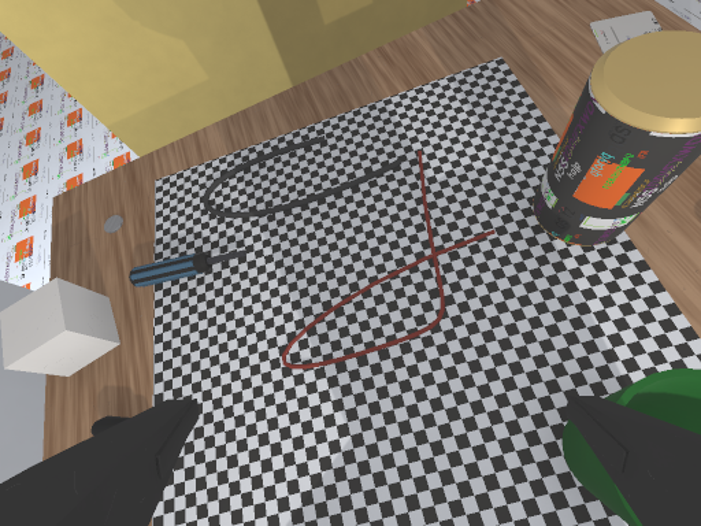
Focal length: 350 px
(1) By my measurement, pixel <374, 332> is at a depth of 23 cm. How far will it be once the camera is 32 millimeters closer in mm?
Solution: 198 millimeters.
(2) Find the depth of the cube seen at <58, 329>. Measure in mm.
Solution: 228 millimeters.
